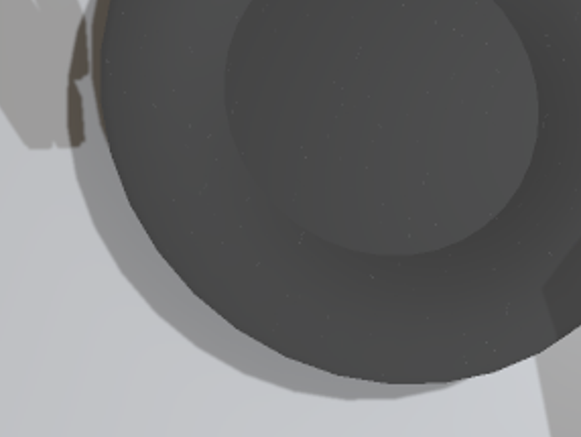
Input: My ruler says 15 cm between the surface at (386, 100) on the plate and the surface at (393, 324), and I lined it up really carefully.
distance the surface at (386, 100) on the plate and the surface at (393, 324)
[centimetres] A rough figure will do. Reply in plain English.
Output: 15 cm
